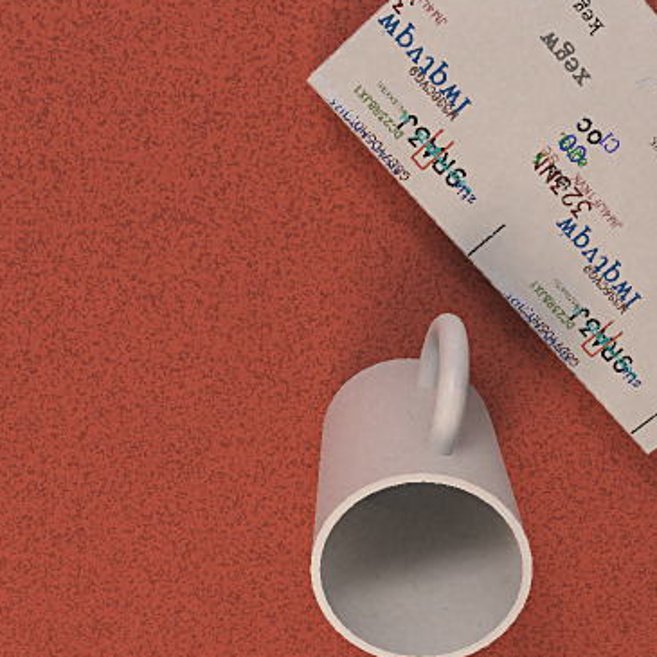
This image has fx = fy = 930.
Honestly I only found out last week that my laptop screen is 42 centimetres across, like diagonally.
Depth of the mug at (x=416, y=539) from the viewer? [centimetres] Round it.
39 centimetres
